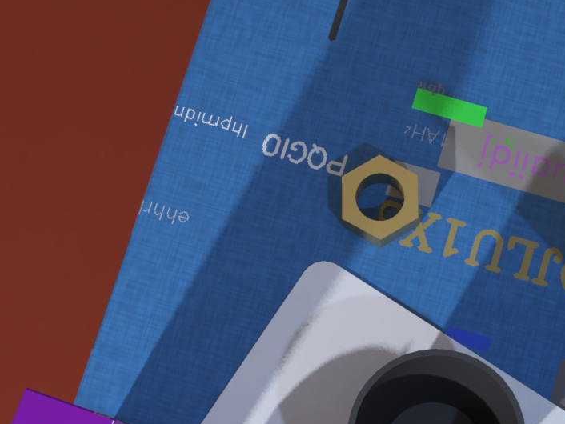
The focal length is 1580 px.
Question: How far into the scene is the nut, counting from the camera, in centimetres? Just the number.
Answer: 80.6

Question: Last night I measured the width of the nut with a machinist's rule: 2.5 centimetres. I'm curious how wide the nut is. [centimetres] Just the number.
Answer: 2.5

